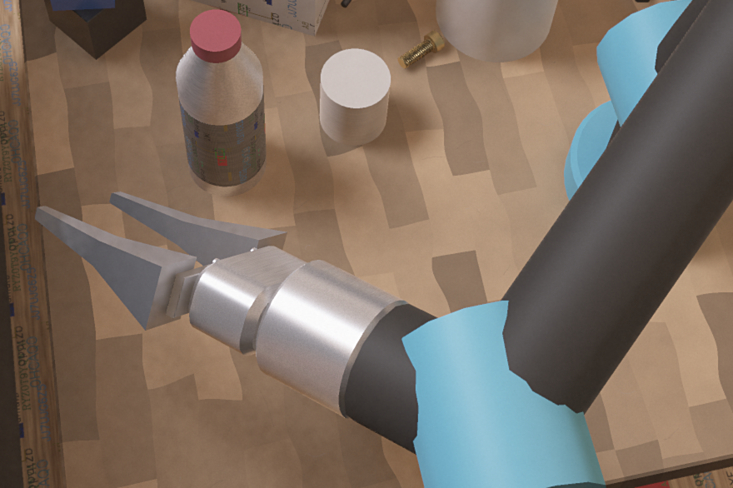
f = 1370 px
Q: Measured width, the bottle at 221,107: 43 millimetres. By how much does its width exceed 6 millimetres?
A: 37 millimetres
